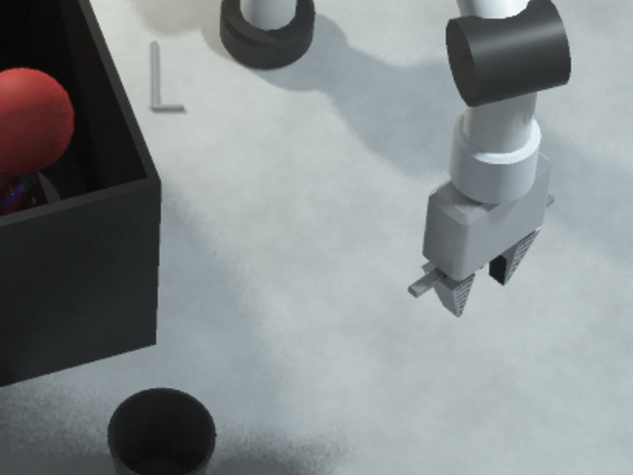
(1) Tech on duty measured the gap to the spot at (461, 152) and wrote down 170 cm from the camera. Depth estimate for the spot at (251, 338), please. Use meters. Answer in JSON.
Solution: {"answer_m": 2}
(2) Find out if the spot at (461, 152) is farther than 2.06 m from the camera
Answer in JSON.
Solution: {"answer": false}
